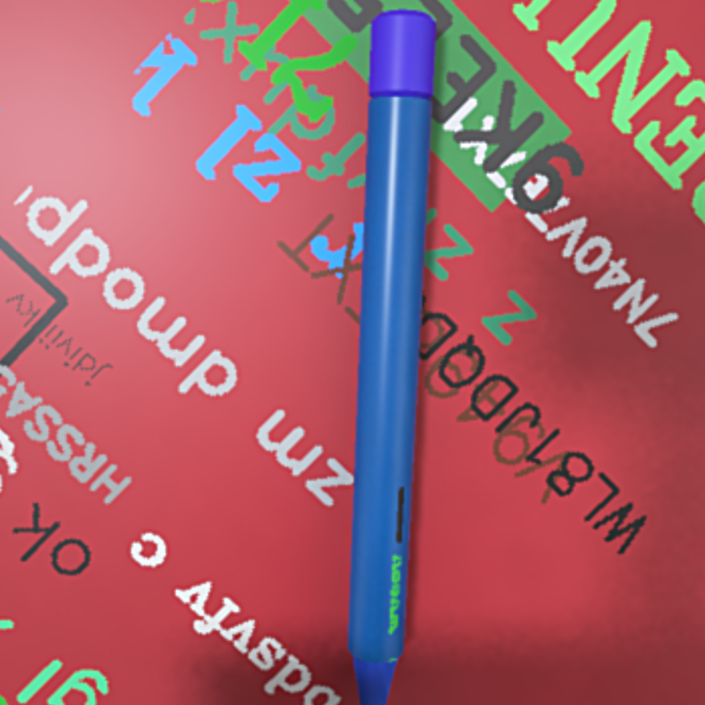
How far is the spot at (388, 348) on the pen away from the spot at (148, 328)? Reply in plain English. The direct distance between the spot at (388, 348) on the pen and the spot at (148, 328) works out to 4.2 cm.
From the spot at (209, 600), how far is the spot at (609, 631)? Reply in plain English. A straight line from the spot at (209, 600) to the spot at (609, 631) would be 7.5 cm long.
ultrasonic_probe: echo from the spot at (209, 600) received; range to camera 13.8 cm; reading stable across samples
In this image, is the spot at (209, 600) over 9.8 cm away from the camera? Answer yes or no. yes
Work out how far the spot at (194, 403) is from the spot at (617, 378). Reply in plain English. A string stretched from the spot at (194, 403) to the spot at (617, 378) would measure 7.5 cm.
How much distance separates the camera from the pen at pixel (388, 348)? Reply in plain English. The pen at pixel (388, 348) is at a depth of 12 cm.
